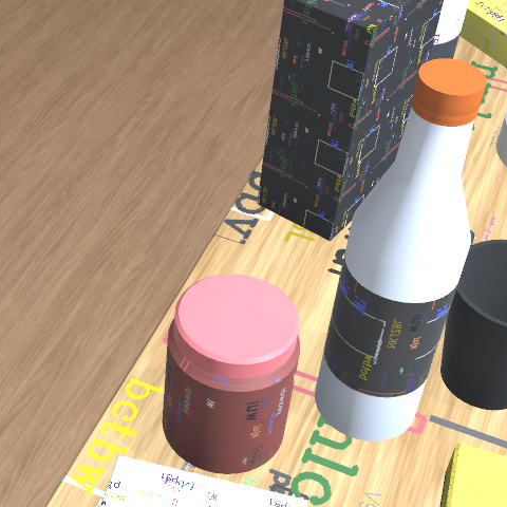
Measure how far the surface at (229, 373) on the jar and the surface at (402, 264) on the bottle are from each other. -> Straight-line distance, the surface at (229, 373) on the jar to the surface at (402, 264) on the bottle: 0.101 metres.
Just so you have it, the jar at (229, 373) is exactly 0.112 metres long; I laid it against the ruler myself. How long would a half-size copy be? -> That would be 0.056 metres.
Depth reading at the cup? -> The z-distance from the camera to the cup is 0.589 metres.
